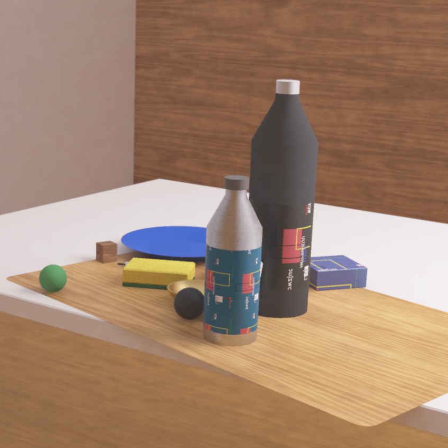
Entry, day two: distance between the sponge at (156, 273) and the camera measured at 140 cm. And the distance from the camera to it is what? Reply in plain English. Using the given value, 140 cm.
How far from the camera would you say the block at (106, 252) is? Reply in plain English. The camera is 153 cm from the block at (106, 252).
